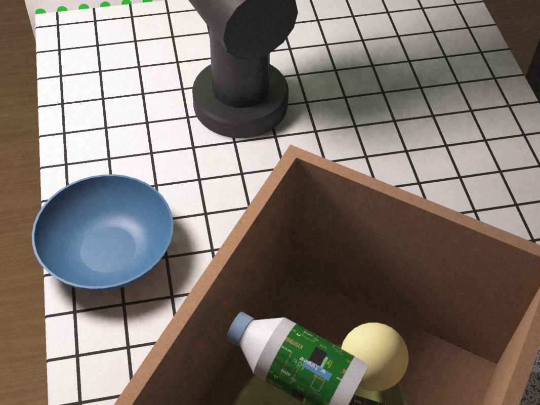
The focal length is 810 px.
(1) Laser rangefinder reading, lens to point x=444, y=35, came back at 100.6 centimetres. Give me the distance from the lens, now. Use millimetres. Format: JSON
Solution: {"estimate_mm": 1006}
